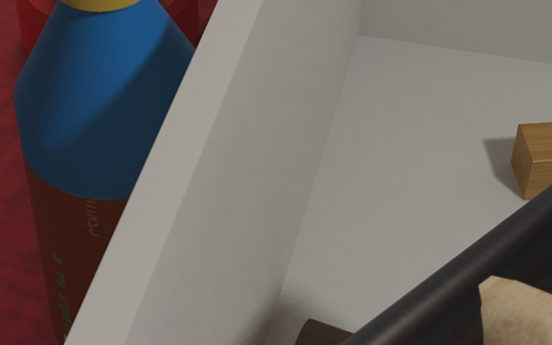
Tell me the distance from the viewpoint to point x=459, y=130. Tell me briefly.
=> Estimated at 553 mm.
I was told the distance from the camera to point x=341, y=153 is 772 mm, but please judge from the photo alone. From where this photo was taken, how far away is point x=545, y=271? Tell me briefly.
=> Estimated at 320 mm.
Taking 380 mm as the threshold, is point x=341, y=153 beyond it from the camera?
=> yep
